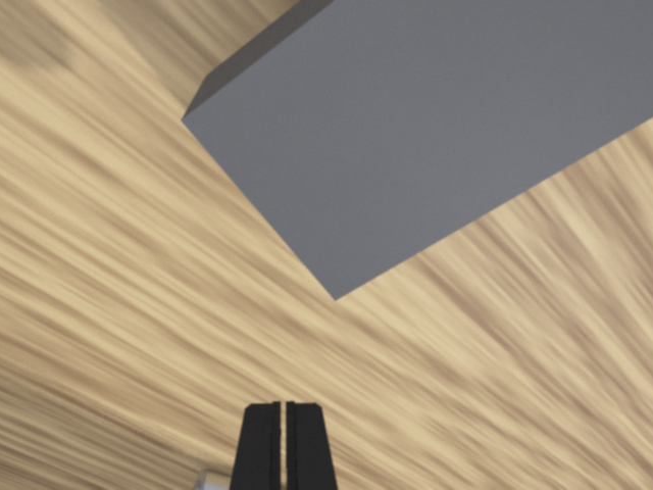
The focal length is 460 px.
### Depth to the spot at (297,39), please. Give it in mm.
89 mm

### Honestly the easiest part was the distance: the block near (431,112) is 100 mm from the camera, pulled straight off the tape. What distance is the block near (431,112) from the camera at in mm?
100 mm

